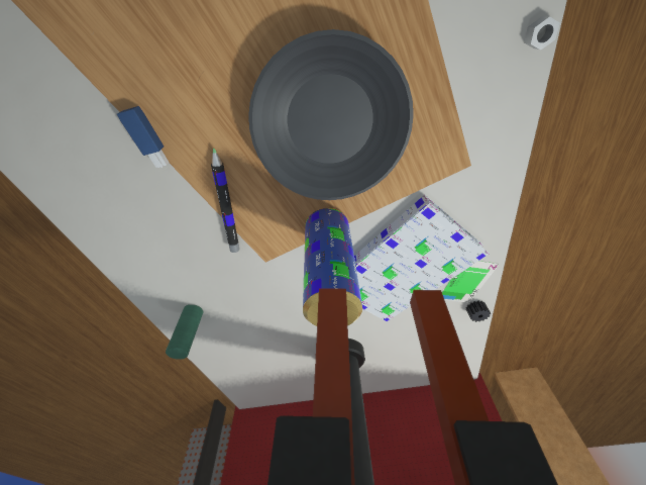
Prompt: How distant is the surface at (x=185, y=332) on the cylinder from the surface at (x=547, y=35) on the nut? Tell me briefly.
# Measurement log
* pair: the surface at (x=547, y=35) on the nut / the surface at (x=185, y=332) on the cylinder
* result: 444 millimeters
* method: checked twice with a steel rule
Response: Straight line: 444 millimeters.

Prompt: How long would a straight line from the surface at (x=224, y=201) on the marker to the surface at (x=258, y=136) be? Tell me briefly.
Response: 77 millimeters

